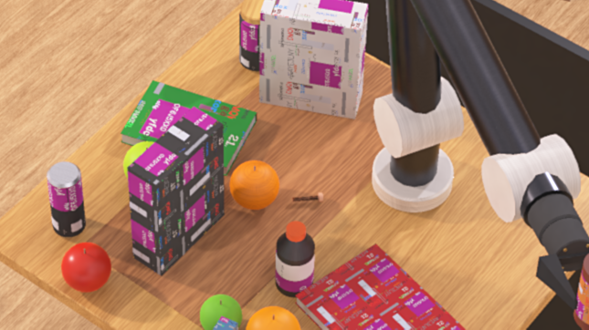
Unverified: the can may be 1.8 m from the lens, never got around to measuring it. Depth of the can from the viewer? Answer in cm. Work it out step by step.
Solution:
Real span ≈ 5.0 cm
Edge pixels: (50, 201), (82, 197)
Apparent span = √((82 − 50)² + (201 − 197)²) = 32 px
Focal length ≈ 1980 px
Distance = focal length × real span / apparent span = 1980 × 5.0 / 32 = 309.4 cm
